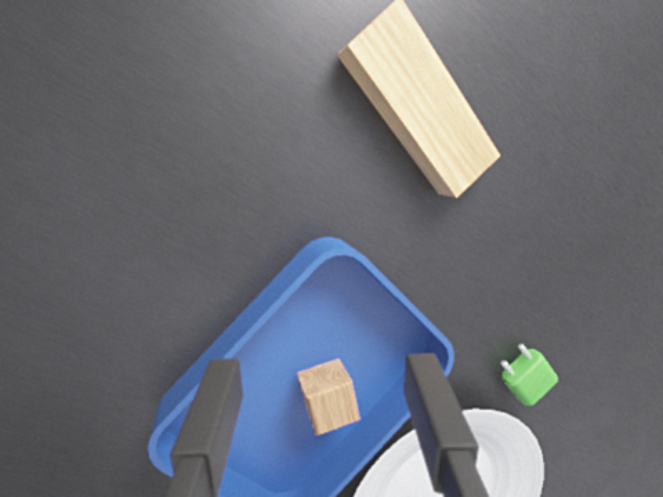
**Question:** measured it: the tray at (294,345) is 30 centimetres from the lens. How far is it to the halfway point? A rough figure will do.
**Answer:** 15 centimetres

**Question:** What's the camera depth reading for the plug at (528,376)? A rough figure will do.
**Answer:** about 36 centimetres

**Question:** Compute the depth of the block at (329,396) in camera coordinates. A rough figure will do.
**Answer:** about 28 centimetres

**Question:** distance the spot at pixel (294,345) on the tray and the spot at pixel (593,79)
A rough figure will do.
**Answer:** about 33 centimetres

